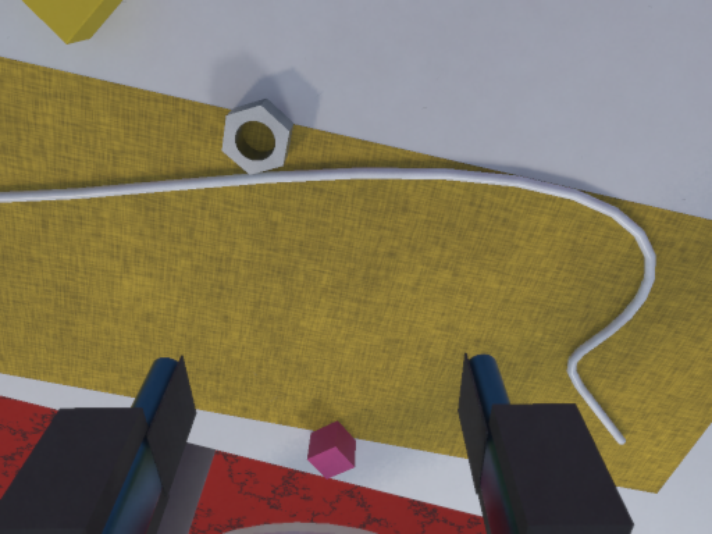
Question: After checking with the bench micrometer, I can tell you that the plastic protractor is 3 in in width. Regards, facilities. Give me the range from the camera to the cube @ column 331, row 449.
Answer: Roughly 14.5 in.

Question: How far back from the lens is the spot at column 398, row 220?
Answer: Estimated at 12.1 in.

